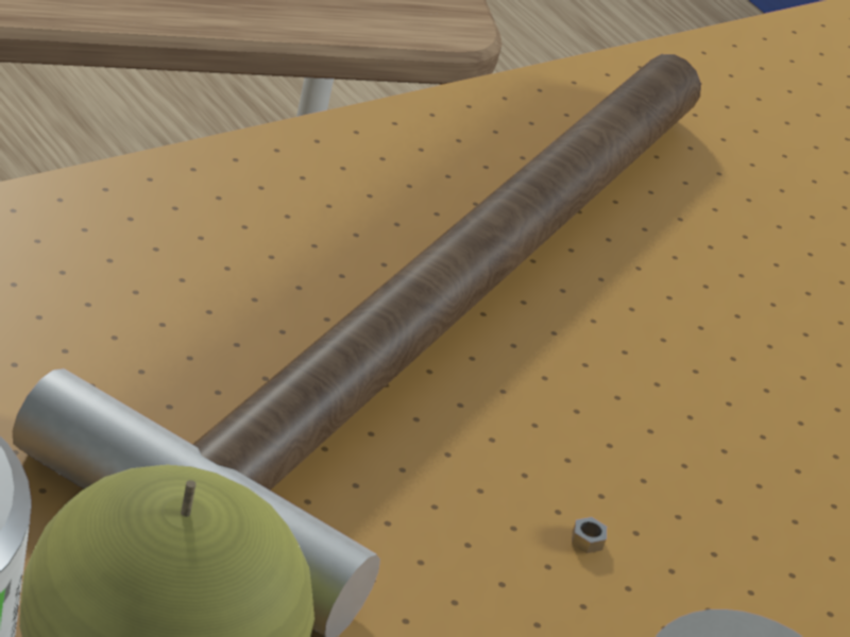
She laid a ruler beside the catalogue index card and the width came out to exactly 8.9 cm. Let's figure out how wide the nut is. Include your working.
Distance from the camera ≈ 66.2 cm
Endpoints: (572, 535), (606, 535)
Apparent size = 606 − 572 = 34 px
Focal length ≈ 2210 px
Real size = distance from the camera × apparent size ÷ focal length = 66.2 × 34 ÷ 2210 = 1.0 cm
